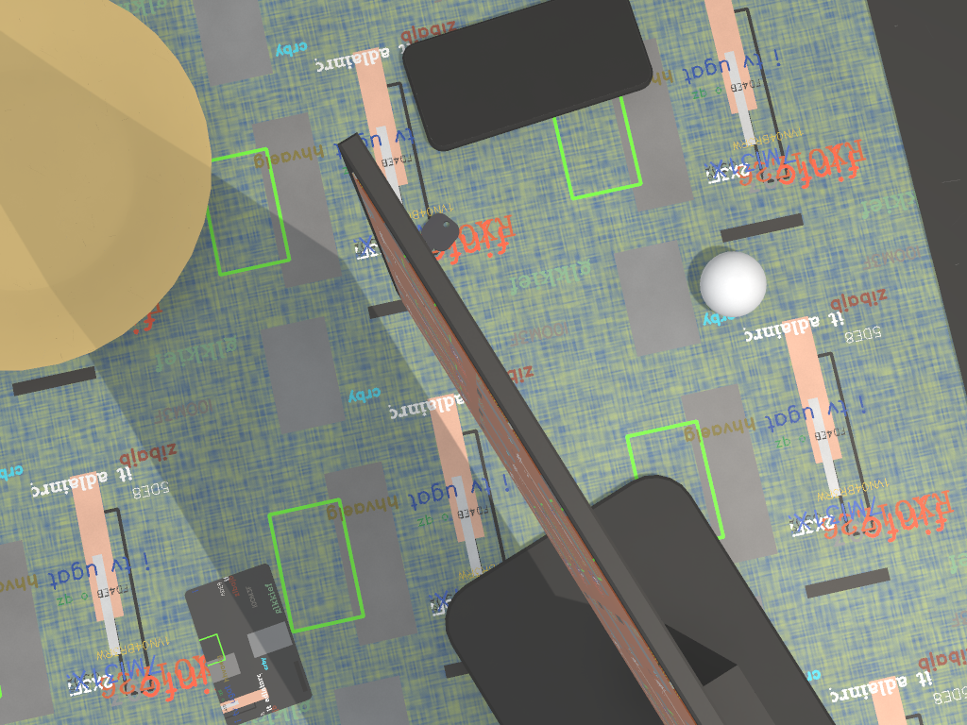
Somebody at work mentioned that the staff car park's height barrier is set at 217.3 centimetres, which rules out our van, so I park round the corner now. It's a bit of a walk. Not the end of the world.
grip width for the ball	3.9 centimetres.
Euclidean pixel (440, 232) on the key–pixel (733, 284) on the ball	18.2 centimetres.
